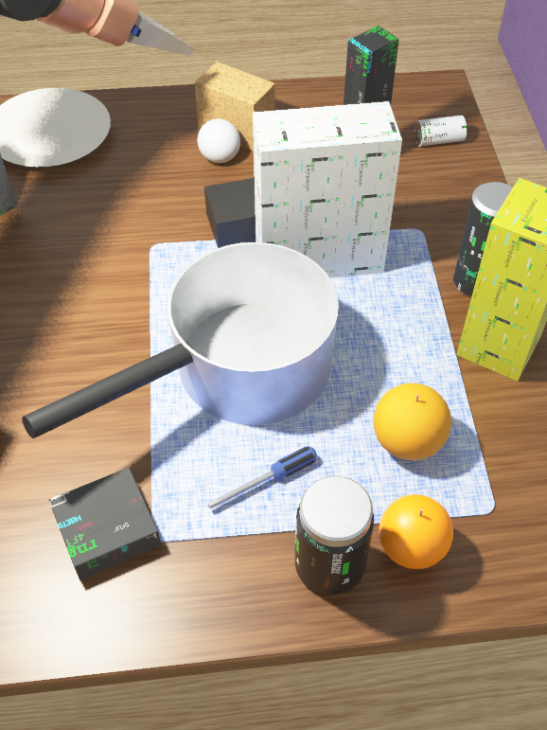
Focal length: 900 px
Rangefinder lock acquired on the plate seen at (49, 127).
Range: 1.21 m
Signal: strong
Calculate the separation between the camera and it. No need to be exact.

1.21 m.

